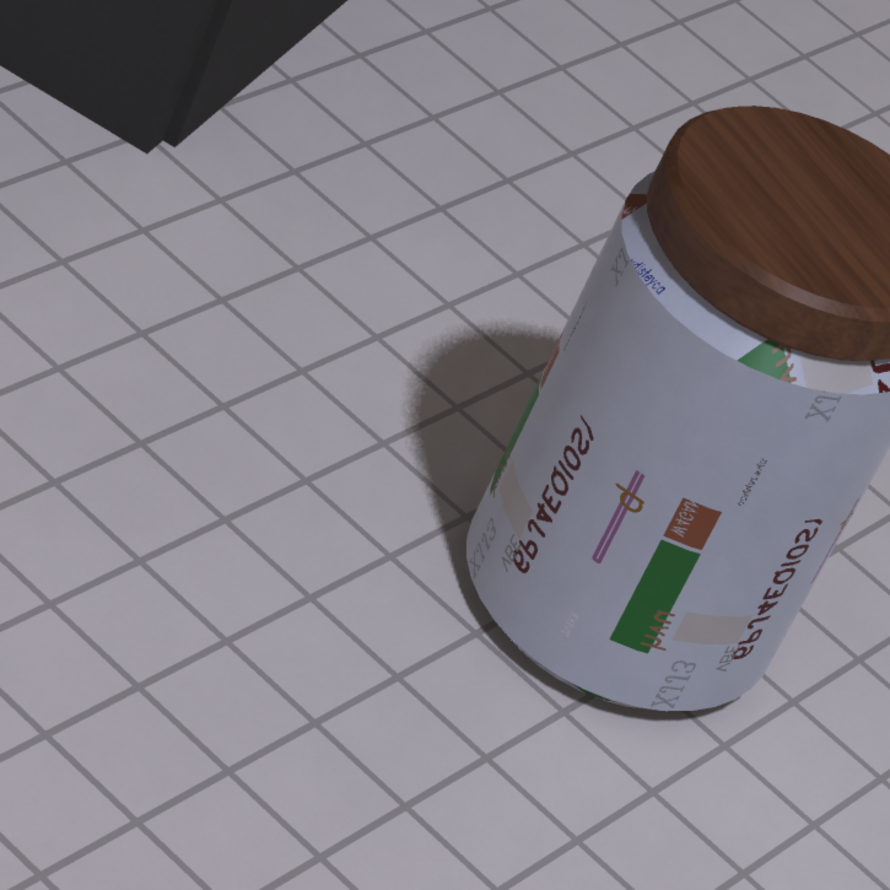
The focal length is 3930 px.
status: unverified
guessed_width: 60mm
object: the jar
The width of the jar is 75mm.
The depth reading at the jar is 836mm.
